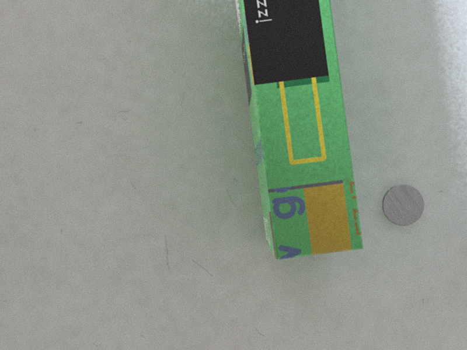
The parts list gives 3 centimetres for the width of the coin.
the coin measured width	3 centimetres
